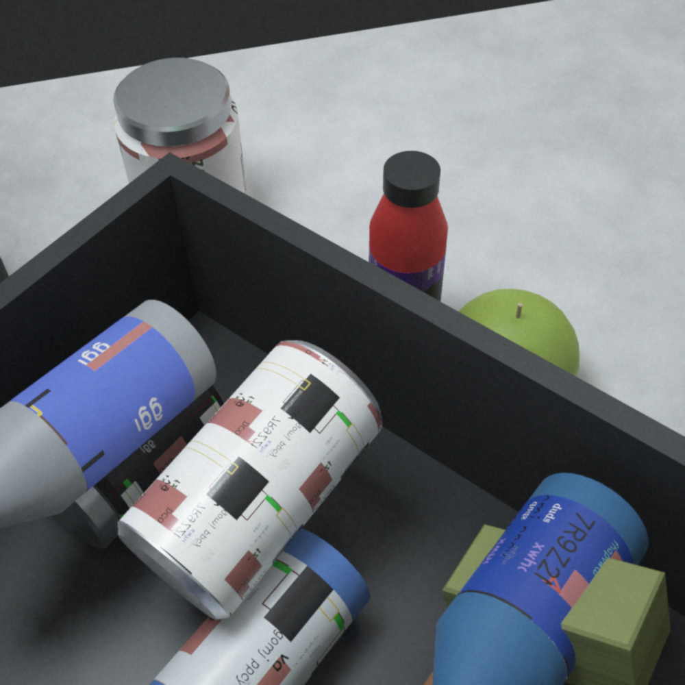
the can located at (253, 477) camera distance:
41.6 centimeters
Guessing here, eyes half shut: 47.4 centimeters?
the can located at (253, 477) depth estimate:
41.6 centimeters
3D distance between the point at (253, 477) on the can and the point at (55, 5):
207.1 centimeters
